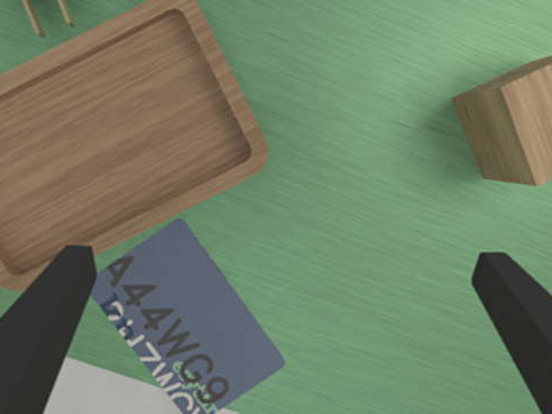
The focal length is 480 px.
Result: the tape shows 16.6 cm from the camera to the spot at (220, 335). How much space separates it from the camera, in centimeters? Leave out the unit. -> 16.6
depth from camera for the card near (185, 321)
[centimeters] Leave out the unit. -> 16.4
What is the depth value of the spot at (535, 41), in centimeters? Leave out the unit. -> 16.3
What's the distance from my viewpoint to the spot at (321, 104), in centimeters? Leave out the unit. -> 16
